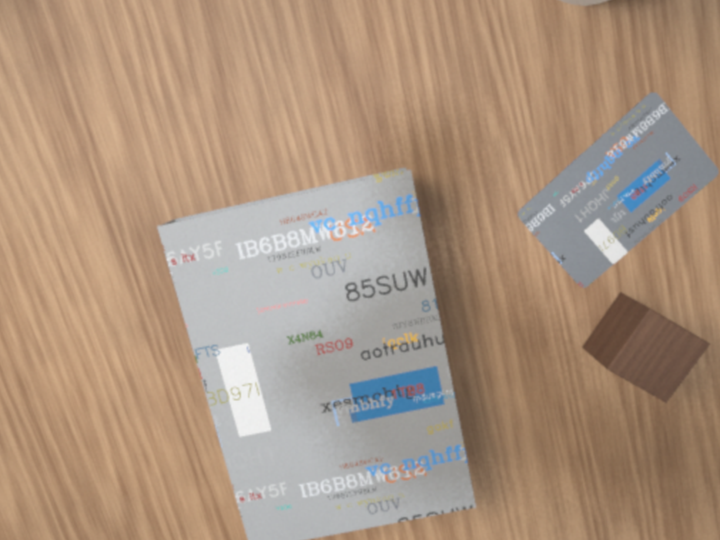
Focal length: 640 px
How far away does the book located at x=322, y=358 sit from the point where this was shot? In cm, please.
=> around 30.9 centimeters
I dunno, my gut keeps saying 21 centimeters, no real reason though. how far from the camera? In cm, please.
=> around 30.9 centimeters
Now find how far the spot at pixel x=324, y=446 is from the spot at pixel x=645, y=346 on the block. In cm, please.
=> around 16.1 centimeters
